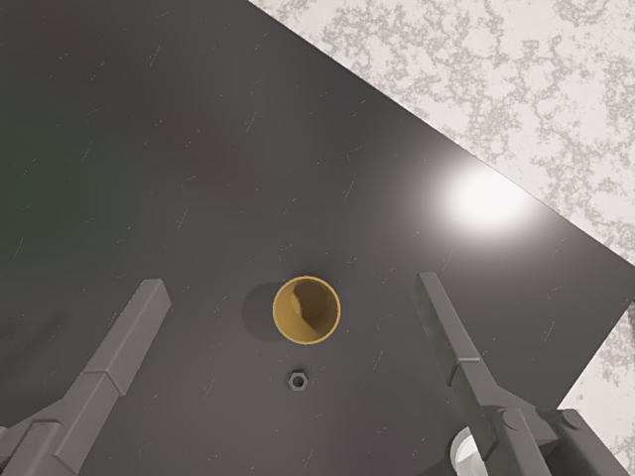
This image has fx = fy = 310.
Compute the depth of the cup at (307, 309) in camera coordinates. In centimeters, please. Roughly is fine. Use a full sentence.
The scene depth at the cup at (307, 309) is 46 cm.
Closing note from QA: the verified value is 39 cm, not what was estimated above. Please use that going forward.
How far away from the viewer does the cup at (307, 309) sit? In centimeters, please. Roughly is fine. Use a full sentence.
The z-distance from the camera to the cup at (307, 309) is 39 cm.
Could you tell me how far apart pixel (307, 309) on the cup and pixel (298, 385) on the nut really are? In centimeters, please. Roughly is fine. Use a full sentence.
Between pixel (307, 309) on the cup and pixel (298, 385) on the nut, the distance is 9 cm.
